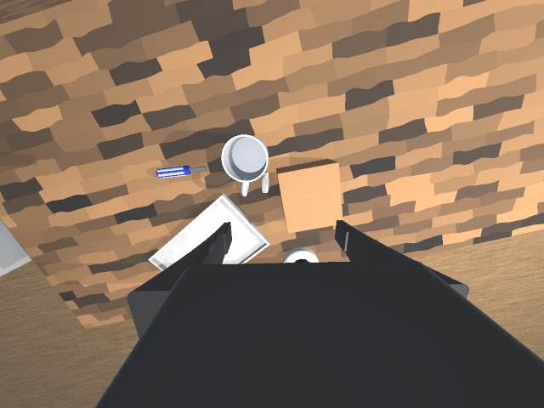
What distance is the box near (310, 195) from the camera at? Approximately 374mm
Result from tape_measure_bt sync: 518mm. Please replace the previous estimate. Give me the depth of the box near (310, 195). 518mm
